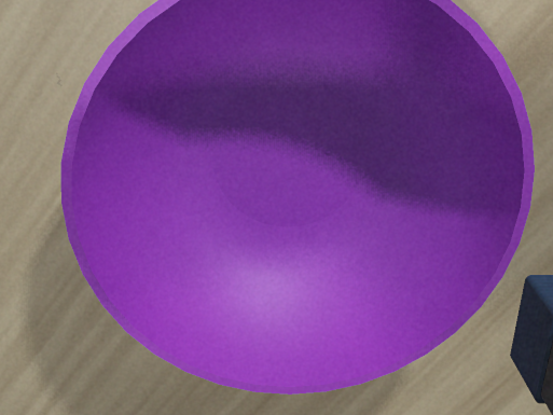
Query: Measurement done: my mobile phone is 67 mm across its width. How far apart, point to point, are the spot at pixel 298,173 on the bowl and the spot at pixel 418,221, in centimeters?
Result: 4.6 cm
